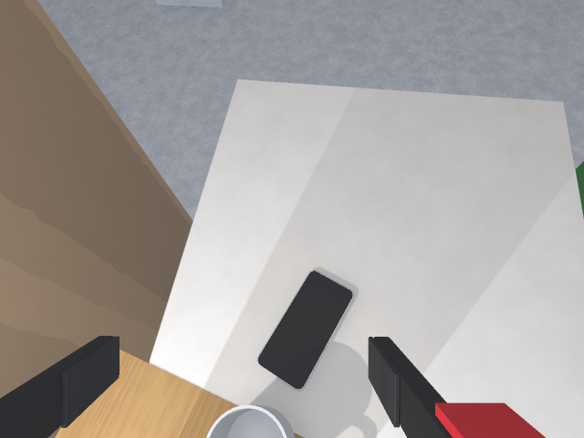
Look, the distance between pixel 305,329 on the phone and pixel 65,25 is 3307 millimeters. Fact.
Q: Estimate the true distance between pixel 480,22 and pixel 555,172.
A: about 2344 millimeters
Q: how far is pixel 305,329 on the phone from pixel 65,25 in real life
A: 3307 millimeters
